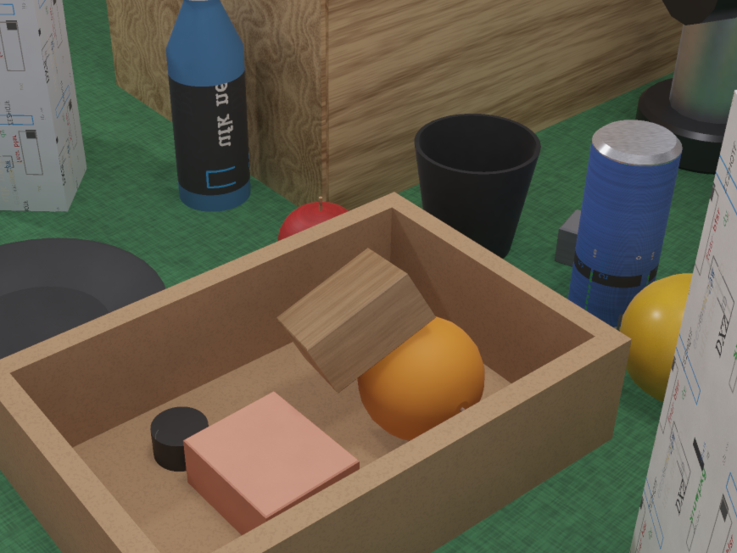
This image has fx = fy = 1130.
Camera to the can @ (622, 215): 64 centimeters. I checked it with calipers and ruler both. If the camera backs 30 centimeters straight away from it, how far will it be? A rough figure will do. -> 94 centimeters
